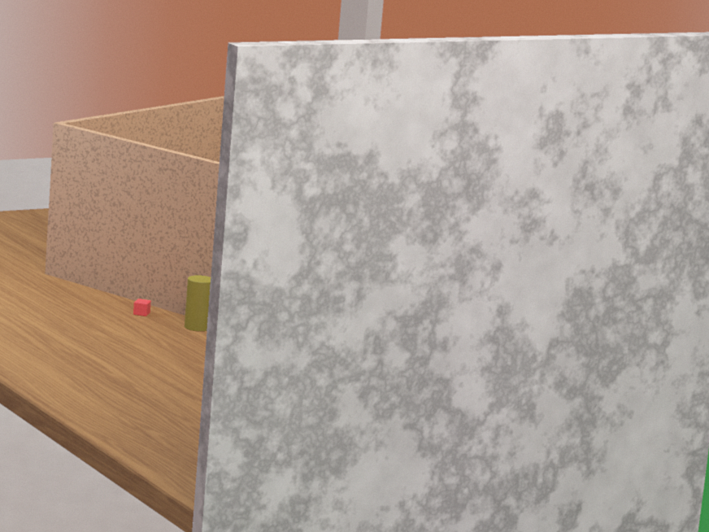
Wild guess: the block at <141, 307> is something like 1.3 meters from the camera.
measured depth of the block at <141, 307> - 3.4 meters
